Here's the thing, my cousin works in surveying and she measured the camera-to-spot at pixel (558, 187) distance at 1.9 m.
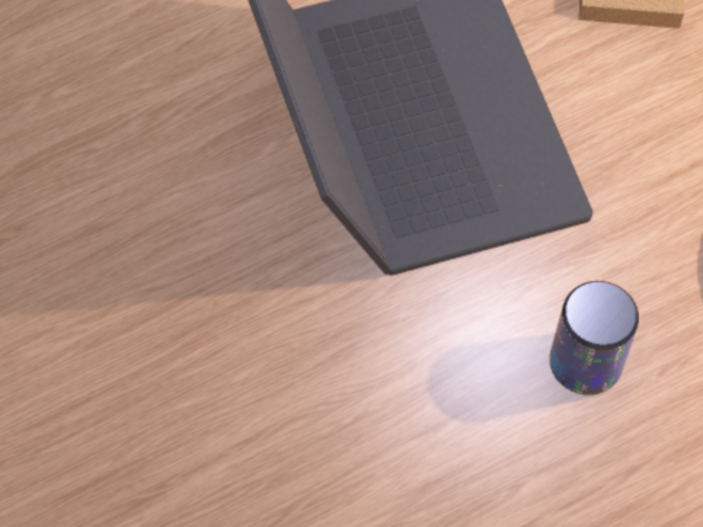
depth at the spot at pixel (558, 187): 1.9 m
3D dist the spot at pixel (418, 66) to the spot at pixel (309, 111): 0.2 m
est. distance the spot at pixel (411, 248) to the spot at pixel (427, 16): 0.2 m
